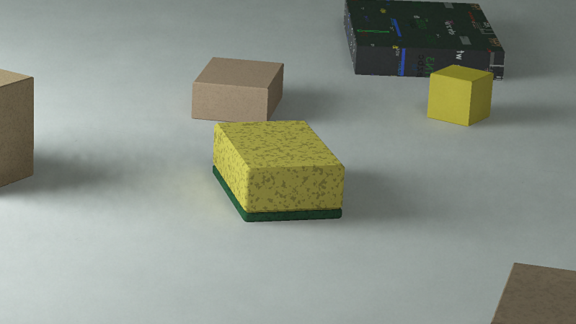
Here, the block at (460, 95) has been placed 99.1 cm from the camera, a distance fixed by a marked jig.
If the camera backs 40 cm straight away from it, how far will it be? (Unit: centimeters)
139.1 cm
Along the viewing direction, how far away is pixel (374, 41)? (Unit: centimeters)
109.2 cm
